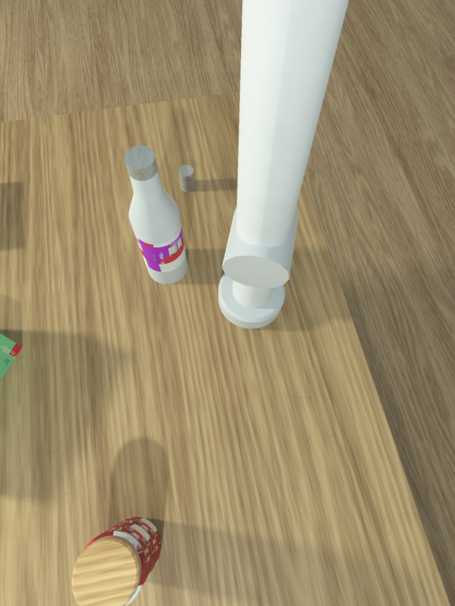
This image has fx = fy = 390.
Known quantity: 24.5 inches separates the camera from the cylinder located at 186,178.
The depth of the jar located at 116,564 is 13.5 inches.
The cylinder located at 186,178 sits 24.5 inches from the camera.
